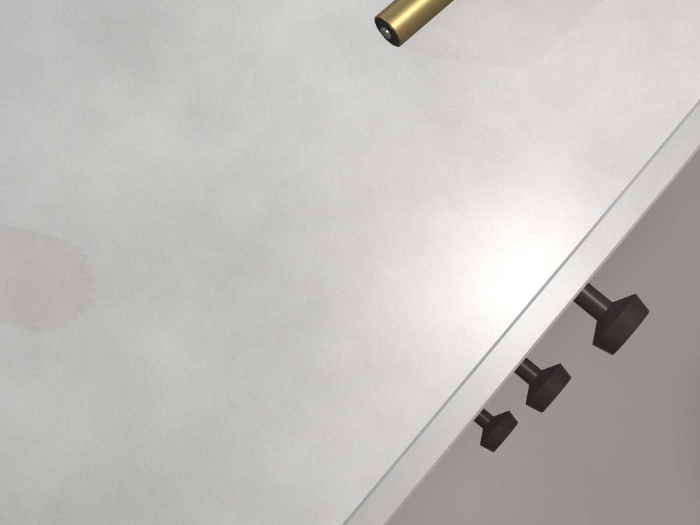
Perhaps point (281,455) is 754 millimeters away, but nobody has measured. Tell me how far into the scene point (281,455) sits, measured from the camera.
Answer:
Looks like 530 millimeters.
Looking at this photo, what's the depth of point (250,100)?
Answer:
The depth is 562 millimeters.
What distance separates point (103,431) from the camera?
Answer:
Looks like 528 millimeters.
